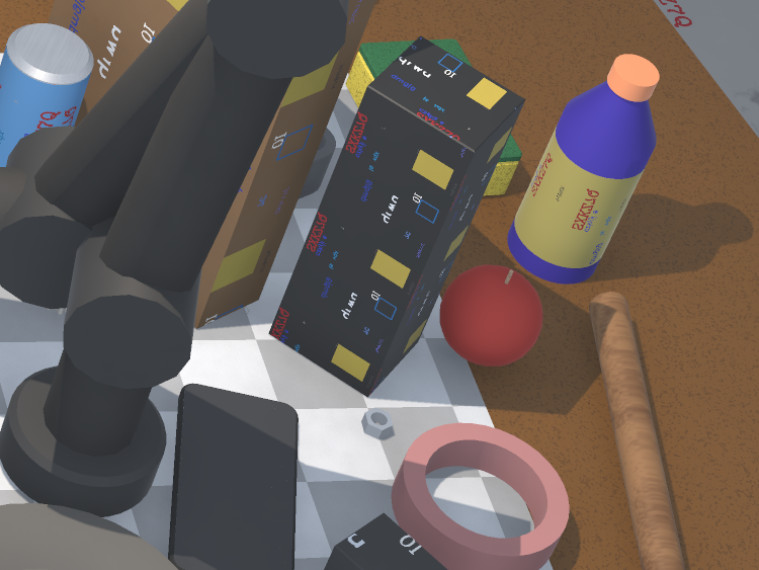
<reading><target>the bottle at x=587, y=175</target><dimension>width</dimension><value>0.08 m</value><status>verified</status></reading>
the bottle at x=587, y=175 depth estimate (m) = 2.72
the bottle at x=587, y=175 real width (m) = 0.08
